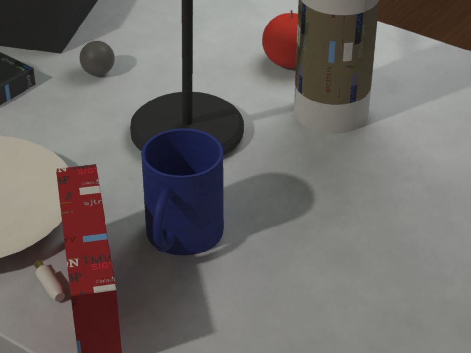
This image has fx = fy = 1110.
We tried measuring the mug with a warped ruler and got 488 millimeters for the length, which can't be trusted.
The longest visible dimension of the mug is 126 millimeters.
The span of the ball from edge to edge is 42 millimeters.
